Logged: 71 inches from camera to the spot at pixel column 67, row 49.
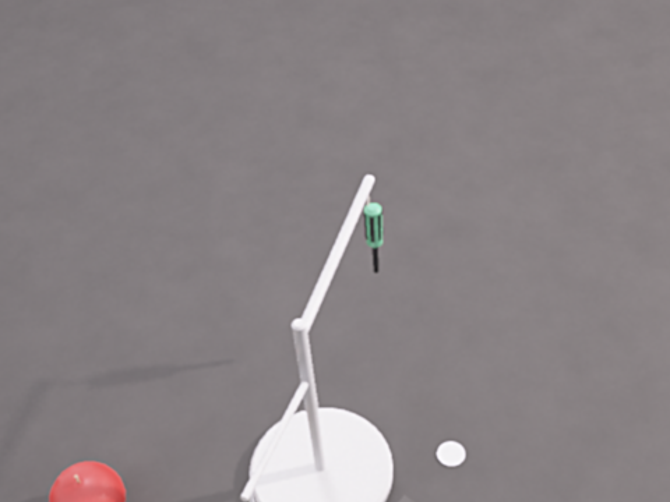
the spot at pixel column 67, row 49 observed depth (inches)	71
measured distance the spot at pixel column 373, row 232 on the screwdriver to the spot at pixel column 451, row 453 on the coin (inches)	11
